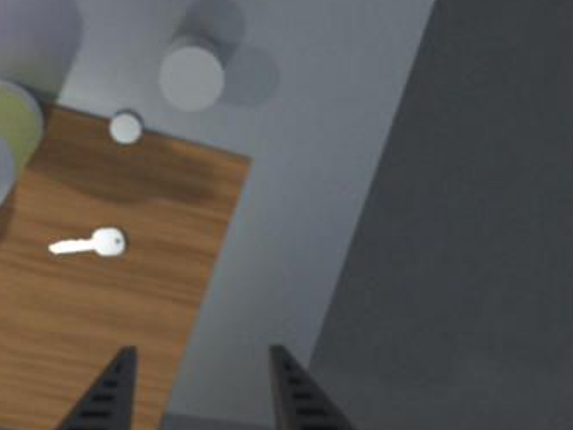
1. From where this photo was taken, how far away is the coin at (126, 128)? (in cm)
about 41.2 centimeters
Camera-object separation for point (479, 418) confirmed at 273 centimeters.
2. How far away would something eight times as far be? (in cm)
2184 centimeters
